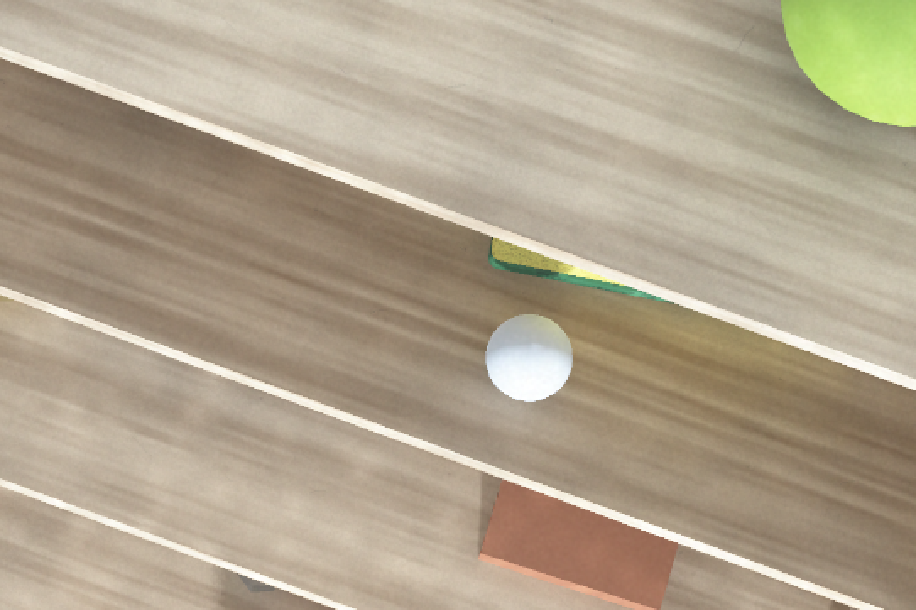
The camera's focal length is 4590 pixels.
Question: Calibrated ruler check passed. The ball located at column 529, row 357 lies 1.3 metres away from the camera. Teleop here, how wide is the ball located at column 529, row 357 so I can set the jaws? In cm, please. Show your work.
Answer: Distance from the camera = 130.0 cm, as given
Edge pixels: (485, 357), (572, 357)
Size in the image = 572 − 485 = 87 px
Real size = distance from the camera × size in the image ÷ focal length = 130.0 × 87 ÷ 4590 = 2.5 cm
